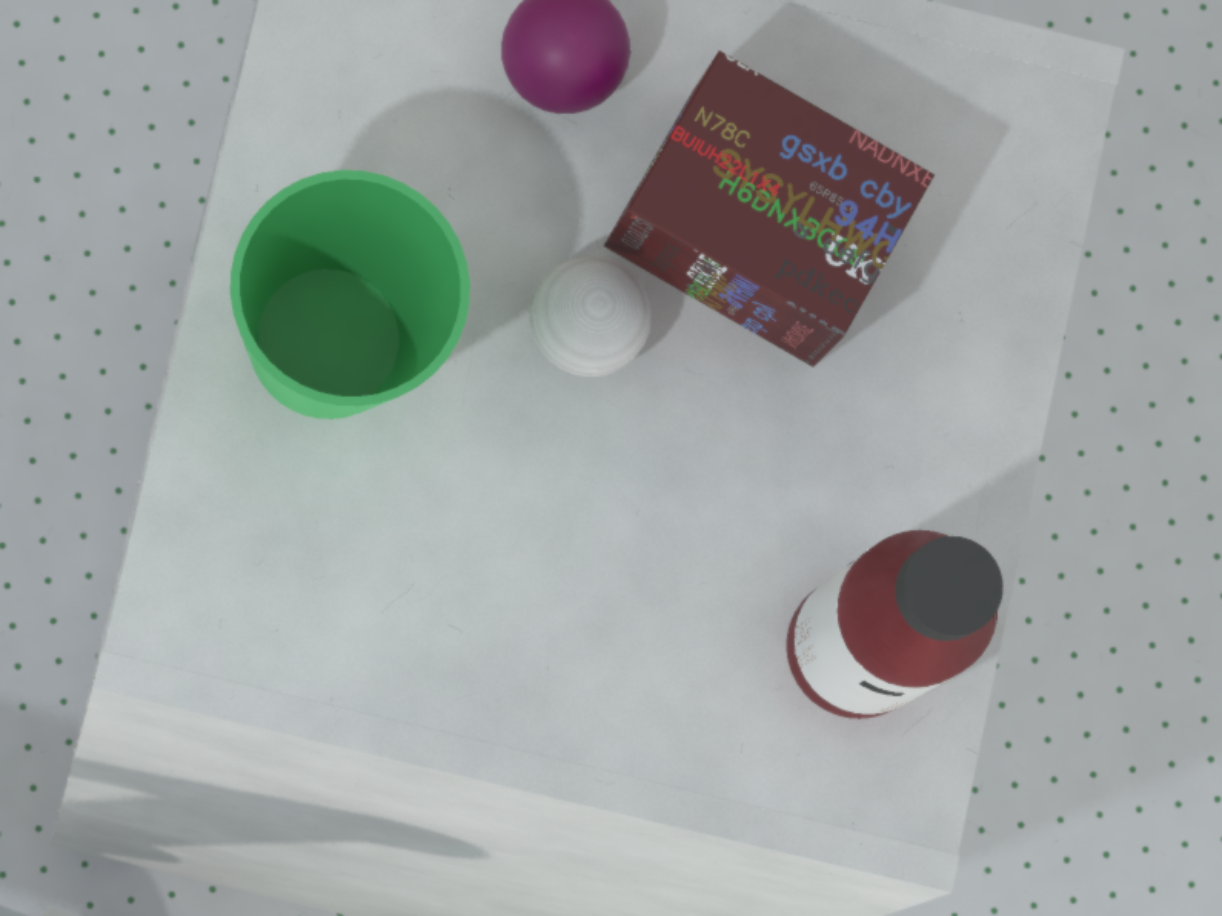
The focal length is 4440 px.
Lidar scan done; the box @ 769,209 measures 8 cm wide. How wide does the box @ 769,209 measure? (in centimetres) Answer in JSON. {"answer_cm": 8}
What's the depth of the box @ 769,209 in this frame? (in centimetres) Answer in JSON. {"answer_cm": 142}
